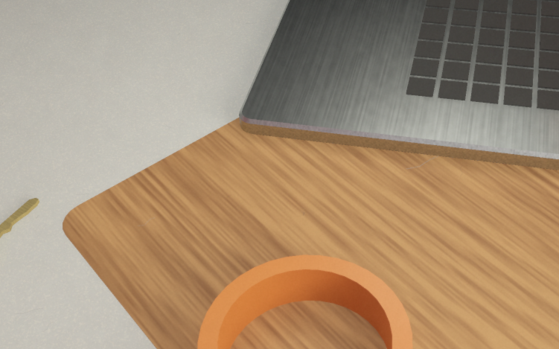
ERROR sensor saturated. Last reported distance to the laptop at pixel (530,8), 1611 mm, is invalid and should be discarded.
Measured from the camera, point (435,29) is 543 mm away.
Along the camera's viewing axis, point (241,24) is 586 mm out.
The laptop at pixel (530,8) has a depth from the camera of 552 mm.
